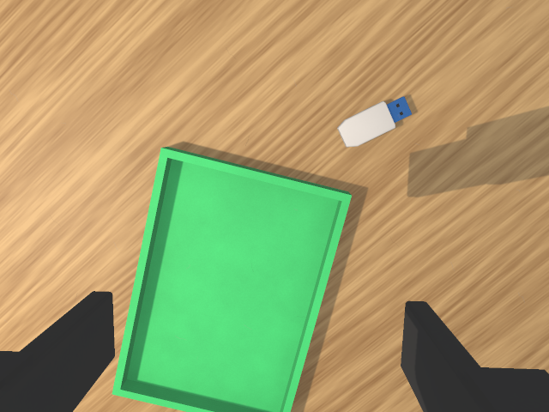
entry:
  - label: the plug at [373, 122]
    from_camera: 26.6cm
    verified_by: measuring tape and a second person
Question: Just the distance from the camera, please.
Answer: 26.6cm

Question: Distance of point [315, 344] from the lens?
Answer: ~30.1cm

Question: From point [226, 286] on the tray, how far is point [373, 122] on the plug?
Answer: ~14.1cm

